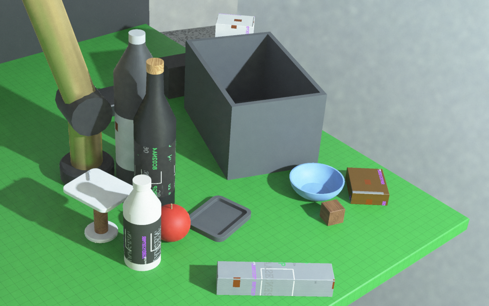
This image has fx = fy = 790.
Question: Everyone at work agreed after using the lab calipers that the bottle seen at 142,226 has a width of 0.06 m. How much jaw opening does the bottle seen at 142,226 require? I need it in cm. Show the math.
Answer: True span = 6.0 cm, as given
So the width is 6.0 cm.
